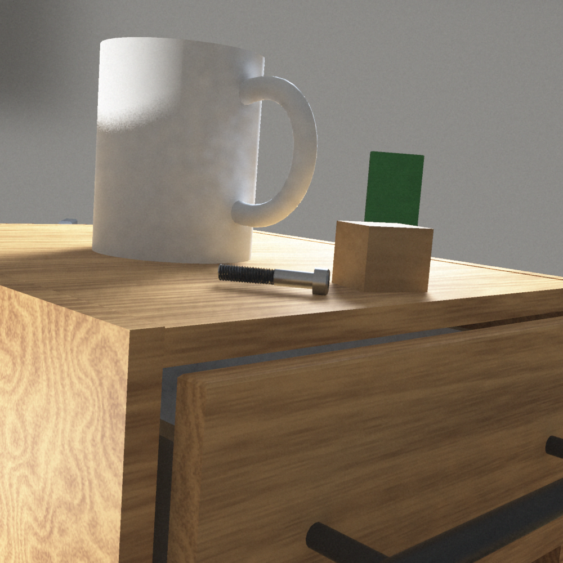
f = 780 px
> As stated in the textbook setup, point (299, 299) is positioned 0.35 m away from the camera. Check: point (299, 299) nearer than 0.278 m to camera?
no
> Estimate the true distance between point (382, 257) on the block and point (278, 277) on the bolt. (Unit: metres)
It comes to 0.057 m.
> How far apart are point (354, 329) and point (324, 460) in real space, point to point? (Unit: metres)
I get 0.059 m.
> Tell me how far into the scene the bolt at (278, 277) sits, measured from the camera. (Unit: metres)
The depth is 0.365 m.
